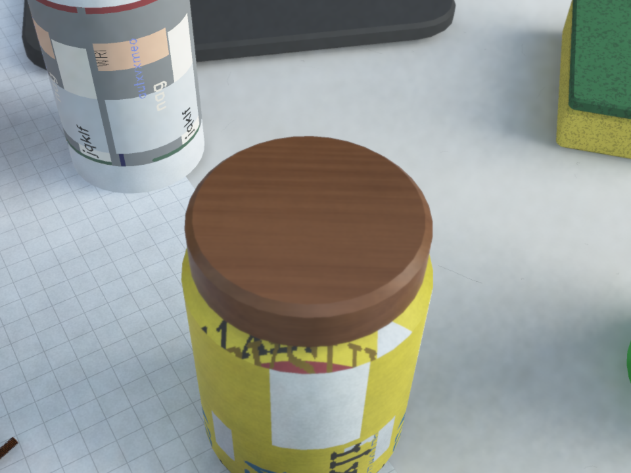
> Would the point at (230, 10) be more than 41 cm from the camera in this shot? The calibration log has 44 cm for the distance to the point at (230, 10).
Yep
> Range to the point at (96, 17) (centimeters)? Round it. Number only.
29
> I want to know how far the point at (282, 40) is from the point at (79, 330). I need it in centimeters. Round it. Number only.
20
